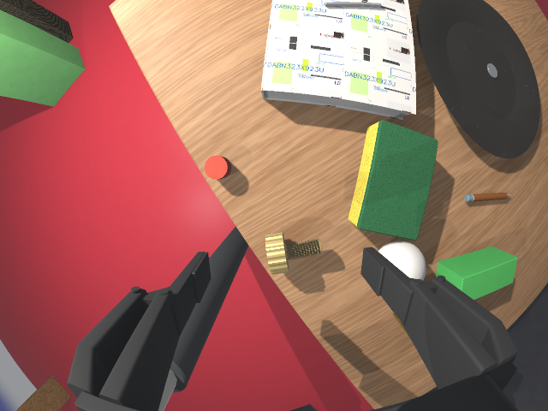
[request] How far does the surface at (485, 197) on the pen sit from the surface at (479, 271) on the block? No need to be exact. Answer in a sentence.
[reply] The Euclidean distance from the surface at (479, 271) on the block to the surface at (485, 197) on the pen measures 9 centimetres.
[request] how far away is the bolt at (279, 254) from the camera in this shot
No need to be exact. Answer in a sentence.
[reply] The distance between the lens and the bolt at (279, 254) is 21 centimetres.
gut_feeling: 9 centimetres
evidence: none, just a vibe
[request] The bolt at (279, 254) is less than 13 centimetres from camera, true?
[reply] No.
